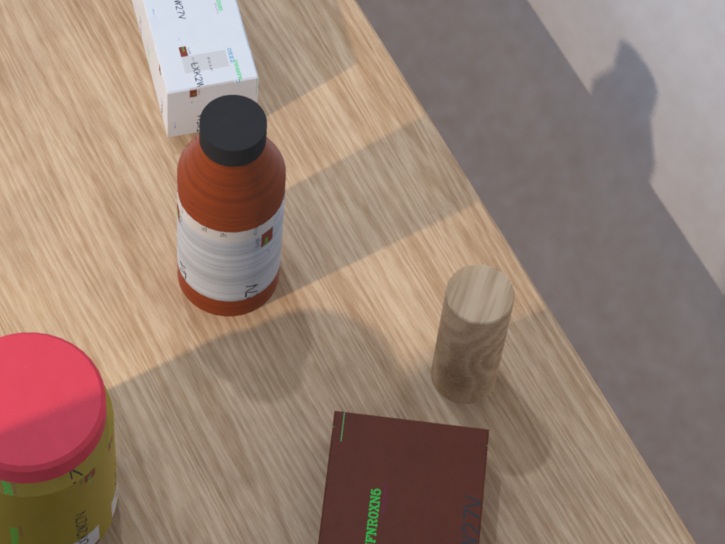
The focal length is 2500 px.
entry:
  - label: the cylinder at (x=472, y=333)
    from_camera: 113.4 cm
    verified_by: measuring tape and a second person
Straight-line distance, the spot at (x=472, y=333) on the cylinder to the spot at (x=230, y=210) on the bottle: 12.3 cm.
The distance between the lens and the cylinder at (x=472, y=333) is 113.4 cm.
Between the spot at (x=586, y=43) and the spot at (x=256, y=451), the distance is 32.5 cm.
